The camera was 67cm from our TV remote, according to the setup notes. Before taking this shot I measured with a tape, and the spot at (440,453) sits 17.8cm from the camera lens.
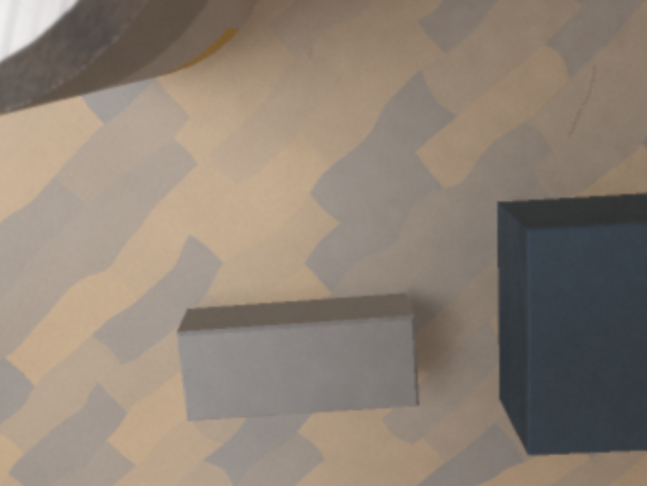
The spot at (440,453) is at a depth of 17.8cm.
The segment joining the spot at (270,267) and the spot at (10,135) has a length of 6cm.
